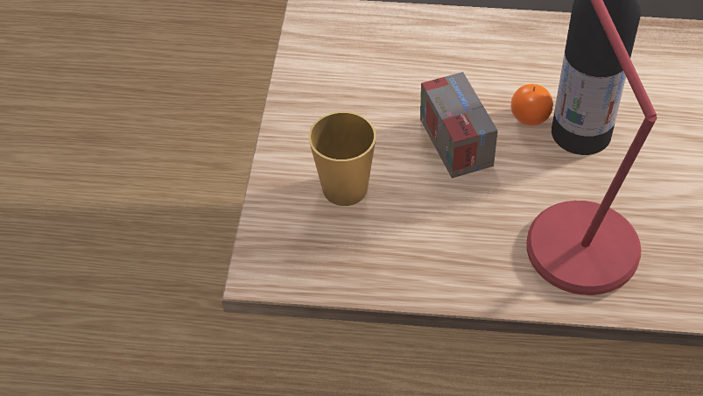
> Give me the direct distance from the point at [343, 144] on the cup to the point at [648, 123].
47.3 centimetres.
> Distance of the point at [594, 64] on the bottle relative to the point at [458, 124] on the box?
20.2 centimetres.
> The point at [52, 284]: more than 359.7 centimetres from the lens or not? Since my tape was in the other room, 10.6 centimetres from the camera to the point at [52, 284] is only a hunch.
No.
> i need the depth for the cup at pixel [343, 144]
148.5 centimetres.
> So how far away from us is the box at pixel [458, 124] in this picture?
147.2 centimetres.
